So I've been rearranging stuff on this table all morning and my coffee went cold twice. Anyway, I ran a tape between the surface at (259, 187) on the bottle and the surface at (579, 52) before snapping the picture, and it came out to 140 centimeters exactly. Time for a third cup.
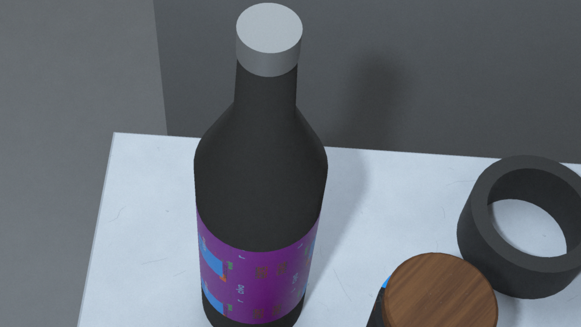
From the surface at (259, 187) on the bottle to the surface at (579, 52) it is 140 centimeters.
